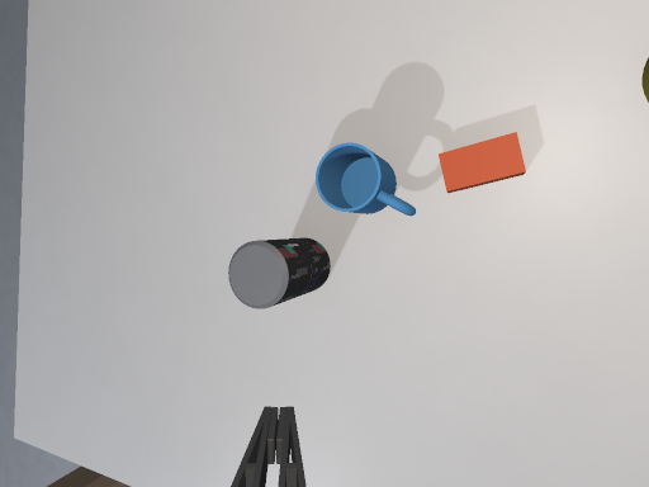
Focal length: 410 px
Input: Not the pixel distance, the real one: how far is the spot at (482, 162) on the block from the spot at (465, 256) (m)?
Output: about 0.099 m
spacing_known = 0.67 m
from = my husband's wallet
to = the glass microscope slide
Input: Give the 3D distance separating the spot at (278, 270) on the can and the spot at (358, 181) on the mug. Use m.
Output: about 0.156 m
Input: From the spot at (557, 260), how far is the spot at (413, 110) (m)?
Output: about 0.215 m
